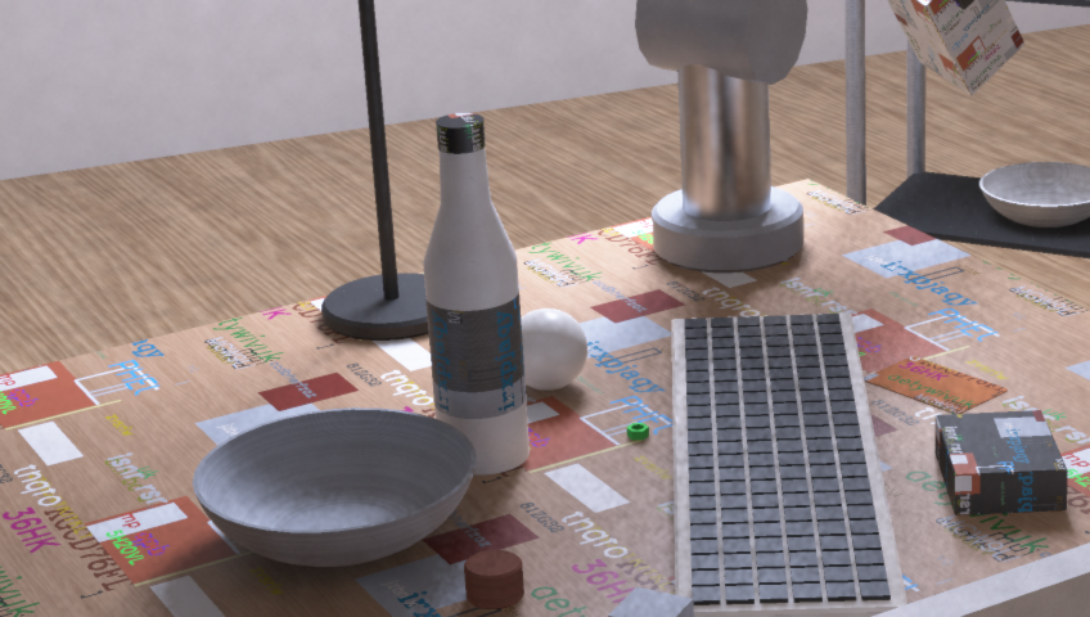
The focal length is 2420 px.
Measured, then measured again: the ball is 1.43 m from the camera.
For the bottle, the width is 0.05 m.
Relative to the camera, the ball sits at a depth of 1.43 m.
